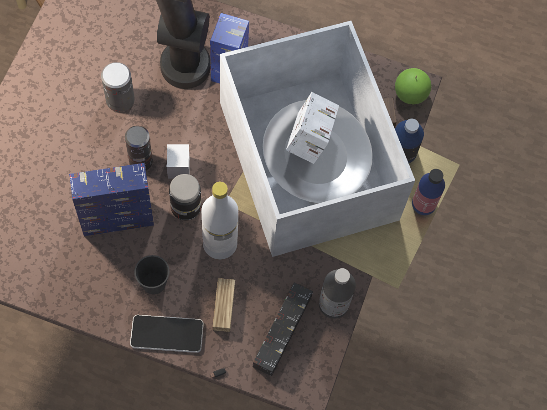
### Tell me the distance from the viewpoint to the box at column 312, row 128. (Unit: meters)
2.35

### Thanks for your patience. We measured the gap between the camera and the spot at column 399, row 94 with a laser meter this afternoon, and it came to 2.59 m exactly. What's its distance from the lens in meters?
2.59

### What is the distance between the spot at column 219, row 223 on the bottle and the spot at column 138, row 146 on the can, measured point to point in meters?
0.28

